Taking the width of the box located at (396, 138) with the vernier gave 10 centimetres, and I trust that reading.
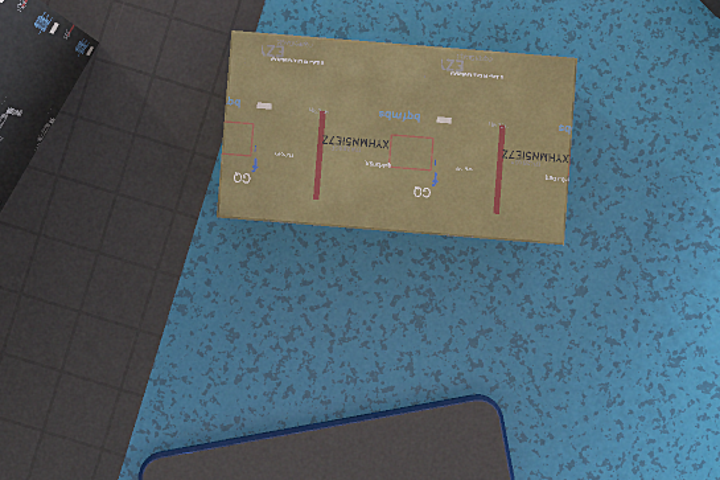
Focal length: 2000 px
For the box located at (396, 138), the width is 10 centimetres.
